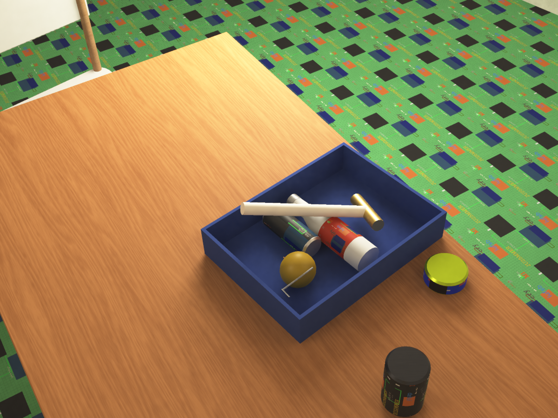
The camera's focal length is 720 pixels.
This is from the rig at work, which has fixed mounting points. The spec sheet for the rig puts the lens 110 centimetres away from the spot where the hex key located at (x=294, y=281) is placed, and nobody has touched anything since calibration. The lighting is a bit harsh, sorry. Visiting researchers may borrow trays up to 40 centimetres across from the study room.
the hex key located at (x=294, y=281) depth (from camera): 110 centimetres
